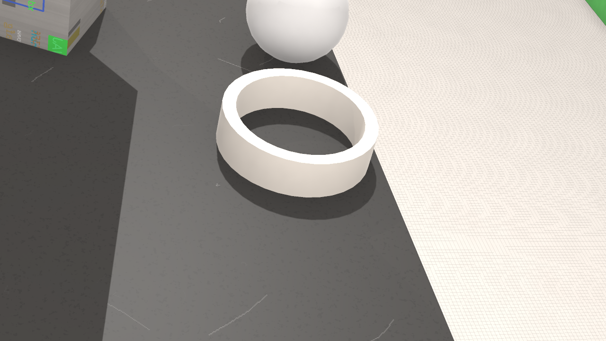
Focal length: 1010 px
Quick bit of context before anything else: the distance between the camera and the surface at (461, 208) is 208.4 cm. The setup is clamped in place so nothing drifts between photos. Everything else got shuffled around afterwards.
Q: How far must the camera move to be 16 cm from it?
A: 192.4 cm
